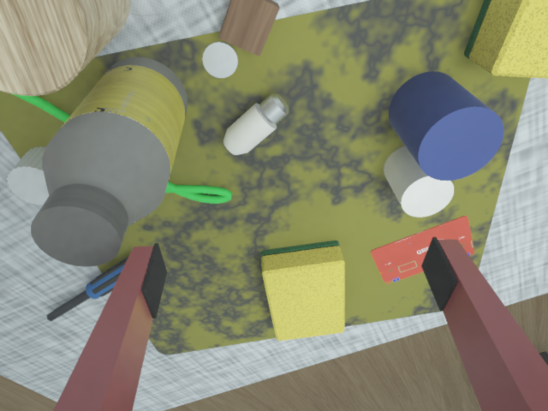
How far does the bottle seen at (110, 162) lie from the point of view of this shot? 5.6 inches.
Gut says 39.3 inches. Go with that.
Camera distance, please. 5.6 inches.
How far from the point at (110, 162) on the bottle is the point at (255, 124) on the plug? 4 inches.
